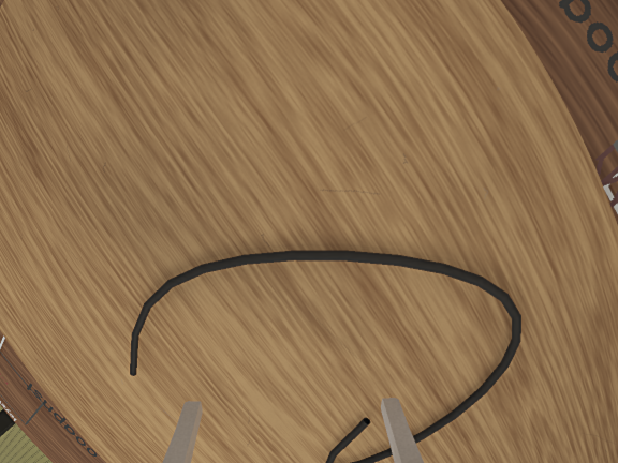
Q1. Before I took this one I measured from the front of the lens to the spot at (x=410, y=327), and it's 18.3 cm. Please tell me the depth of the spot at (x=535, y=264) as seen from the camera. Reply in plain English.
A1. It's 15.9 cm away.

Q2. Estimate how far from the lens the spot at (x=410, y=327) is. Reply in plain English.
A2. Depth: 18.3 cm.

